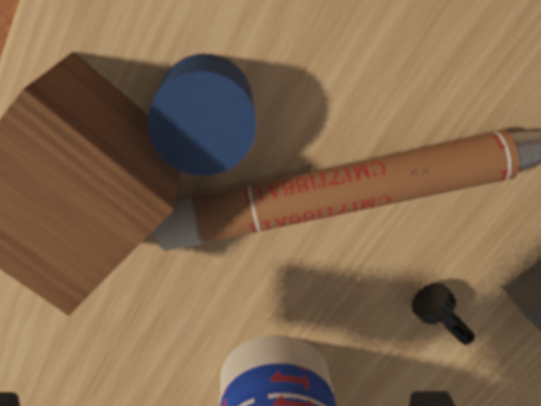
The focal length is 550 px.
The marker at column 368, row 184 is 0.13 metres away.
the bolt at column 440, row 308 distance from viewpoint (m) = 0.147
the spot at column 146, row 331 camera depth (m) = 0.158
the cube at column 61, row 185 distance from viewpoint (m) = 0.099
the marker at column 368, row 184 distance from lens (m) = 0.13
